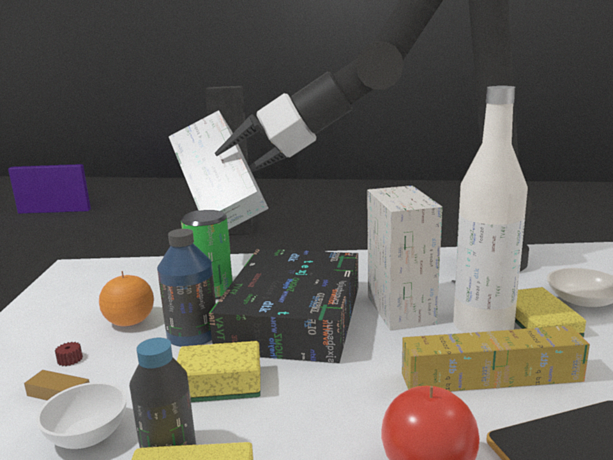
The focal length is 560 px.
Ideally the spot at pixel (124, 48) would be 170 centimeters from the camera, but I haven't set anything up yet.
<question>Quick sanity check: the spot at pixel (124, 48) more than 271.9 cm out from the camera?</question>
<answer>Yes.</answer>
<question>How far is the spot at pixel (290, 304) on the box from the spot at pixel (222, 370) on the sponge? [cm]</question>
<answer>12.8</answer>
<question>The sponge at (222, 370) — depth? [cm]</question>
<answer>59.4</answer>
